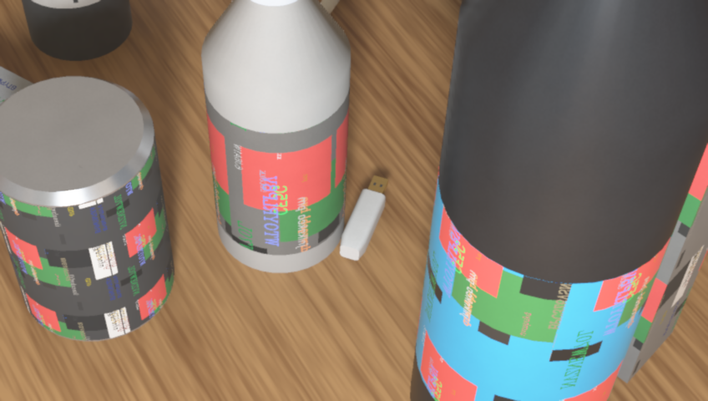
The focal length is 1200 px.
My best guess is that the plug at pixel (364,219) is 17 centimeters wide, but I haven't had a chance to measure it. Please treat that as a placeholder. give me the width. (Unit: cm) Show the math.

Depth ≈ 60.7 cm
Opposite edges: (352, 212), (377, 222)
Span in pixels = sqrt((377 - 352)^2 + (222 - 212)^2) = 27 px
Actual span = depth * span in pixels / focal length = 60.7 * 27 / 1200 = 1.4 cm
